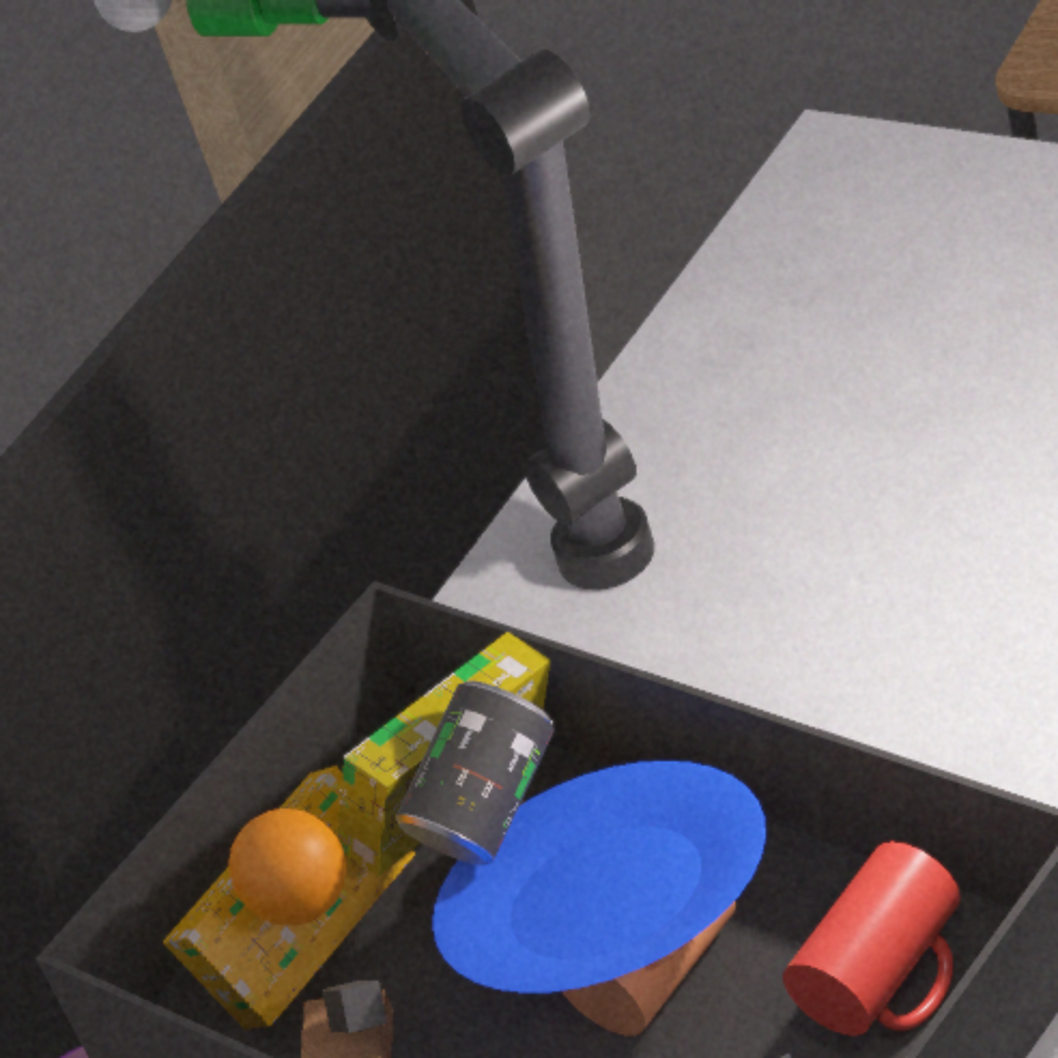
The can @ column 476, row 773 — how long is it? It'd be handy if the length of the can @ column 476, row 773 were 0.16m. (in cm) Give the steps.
Distance from the camera ≈ 226.0 cm
Opposite edges: (438, 851), (511, 695)
Span in pixels = √((511 - 438)² + (851 - 695)²) = 172 px
Focal length ≈ 3310 px
Real span = distance from the camera × span in pixels / focal length = 226.0 × 172 / 3310 = 11.7 cm
